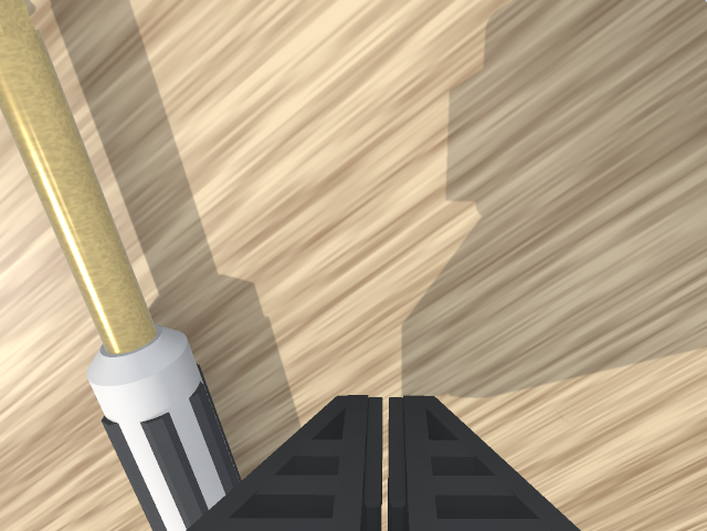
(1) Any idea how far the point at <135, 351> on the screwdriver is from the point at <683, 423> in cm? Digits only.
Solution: 9.5
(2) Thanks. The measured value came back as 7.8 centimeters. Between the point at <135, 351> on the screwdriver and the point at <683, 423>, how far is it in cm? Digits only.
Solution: 7.8
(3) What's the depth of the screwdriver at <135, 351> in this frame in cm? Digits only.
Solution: 7.8
